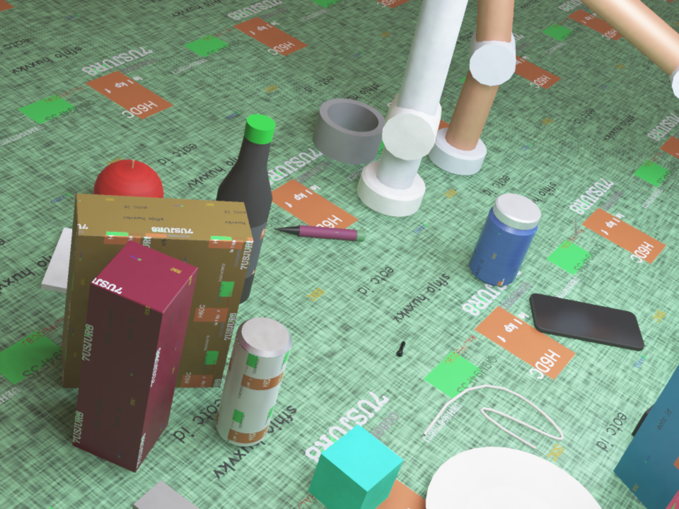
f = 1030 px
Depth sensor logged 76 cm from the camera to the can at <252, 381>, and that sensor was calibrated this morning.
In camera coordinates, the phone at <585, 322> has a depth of 102 cm.
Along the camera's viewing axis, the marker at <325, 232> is 103 cm out.
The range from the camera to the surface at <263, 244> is 101 cm.
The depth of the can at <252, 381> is 76 cm.
